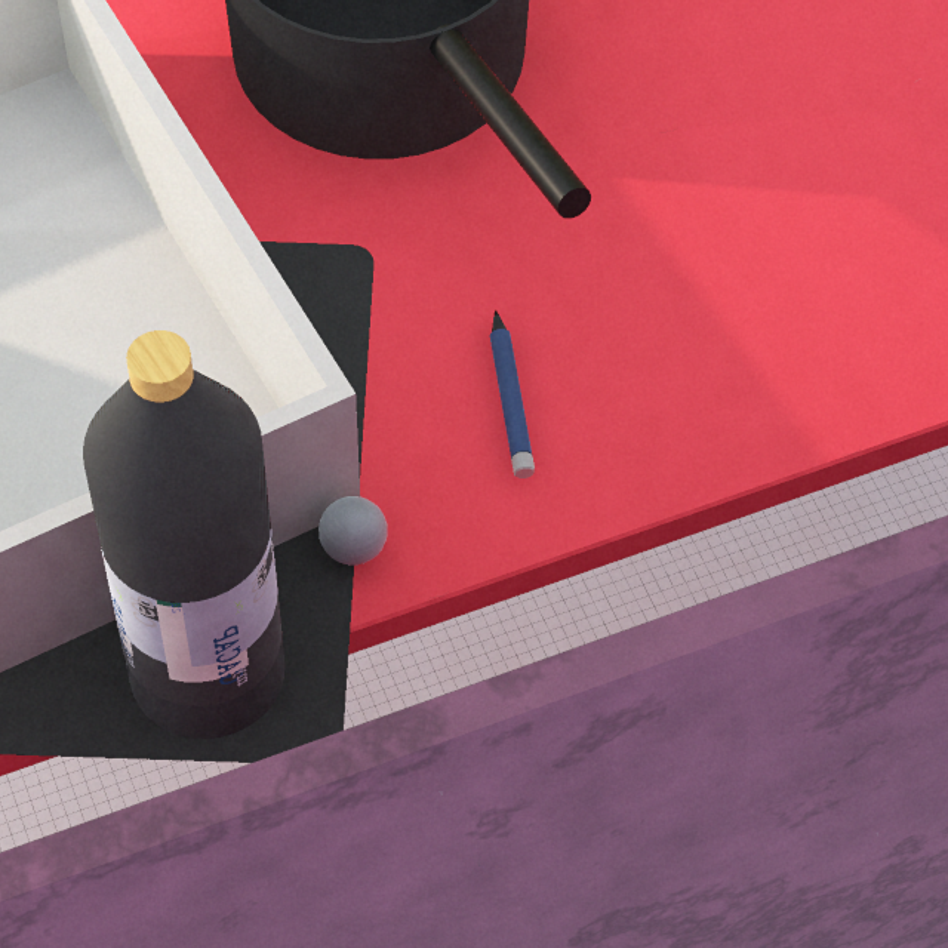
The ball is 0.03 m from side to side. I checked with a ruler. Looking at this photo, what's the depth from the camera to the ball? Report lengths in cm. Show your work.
True span = 3.0 cm (your figure)
Opposite edges: (329, 554), (377, 506)
Apparent span = √((377 - 329)² + (554 - 506)²) = 68 px
Focal length ≈ 2600 px
Distance = focal length × true span / apparent span = 2600 × 3.0 / 68 = 114.7 cm
